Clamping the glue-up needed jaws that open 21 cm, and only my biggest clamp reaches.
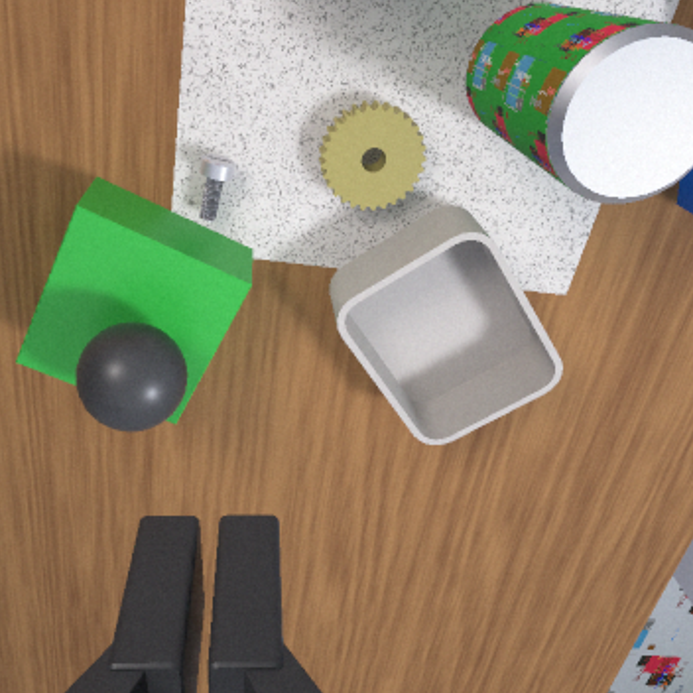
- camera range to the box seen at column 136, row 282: 35 cm
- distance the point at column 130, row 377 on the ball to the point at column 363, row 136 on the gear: 17 cm
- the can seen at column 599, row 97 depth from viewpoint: 26 cm
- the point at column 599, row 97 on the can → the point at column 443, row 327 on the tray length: 20 cm
